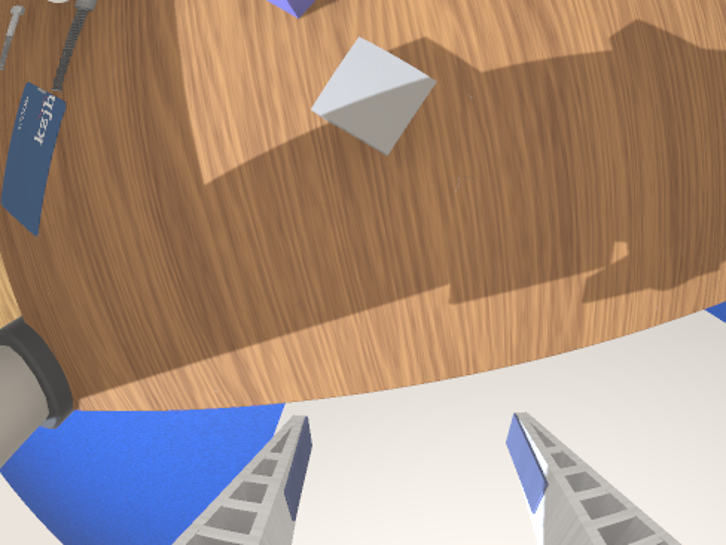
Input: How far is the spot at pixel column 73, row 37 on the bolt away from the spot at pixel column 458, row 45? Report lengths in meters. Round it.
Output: 0.2 meters
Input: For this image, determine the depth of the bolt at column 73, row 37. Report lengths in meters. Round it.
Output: 0.12 meters
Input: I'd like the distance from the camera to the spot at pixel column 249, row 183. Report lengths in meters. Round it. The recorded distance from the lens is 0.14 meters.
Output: 0.14 meters
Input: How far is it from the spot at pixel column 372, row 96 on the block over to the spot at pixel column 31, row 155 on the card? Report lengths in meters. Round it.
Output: 0.2 meters
